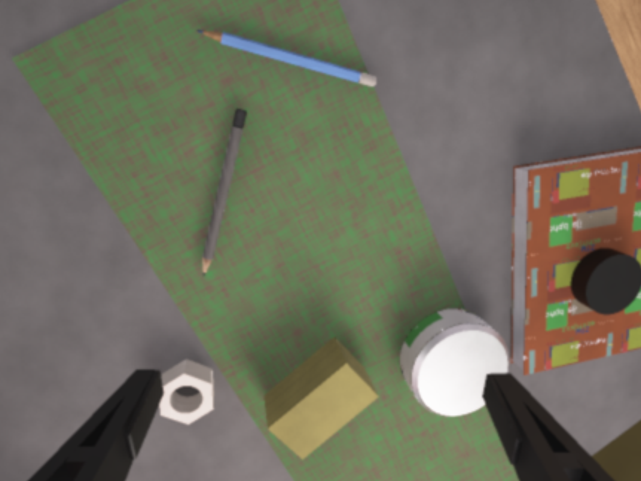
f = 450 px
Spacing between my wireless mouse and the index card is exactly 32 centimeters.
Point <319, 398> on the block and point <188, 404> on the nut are 10.5 centimeters apart.
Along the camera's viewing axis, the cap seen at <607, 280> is 36.4 centimeters out.
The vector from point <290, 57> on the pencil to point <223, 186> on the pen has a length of 9.8 centimeters.
